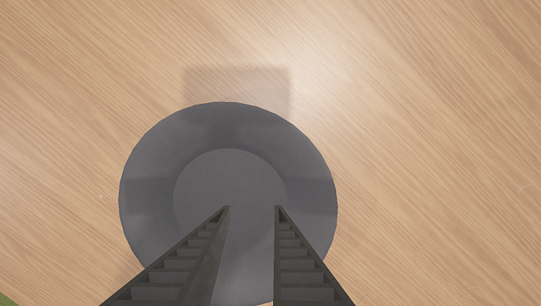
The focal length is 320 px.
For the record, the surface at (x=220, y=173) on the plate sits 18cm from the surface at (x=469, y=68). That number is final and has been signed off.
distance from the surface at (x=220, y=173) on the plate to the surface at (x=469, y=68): 18cm.
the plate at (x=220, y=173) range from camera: 22.8cm.
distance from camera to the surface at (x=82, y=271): 25.5cm.
